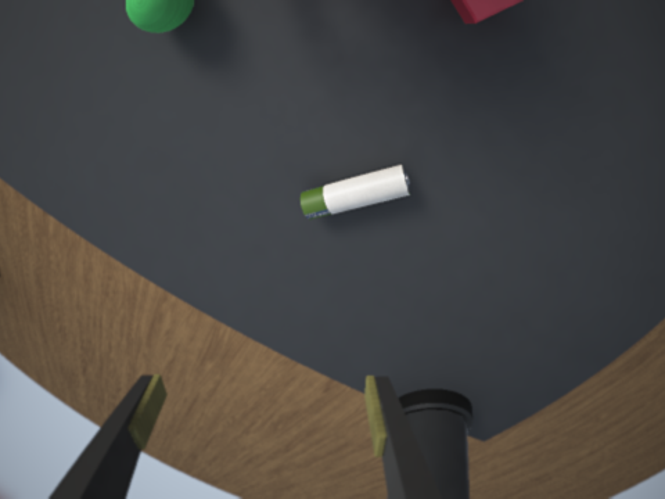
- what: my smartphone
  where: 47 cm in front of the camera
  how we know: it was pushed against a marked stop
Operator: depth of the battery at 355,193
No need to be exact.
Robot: 21 cm
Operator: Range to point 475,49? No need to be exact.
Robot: 17 cm
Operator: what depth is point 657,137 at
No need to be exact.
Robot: 16 cm
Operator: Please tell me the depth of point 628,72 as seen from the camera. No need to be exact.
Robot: 15 cm
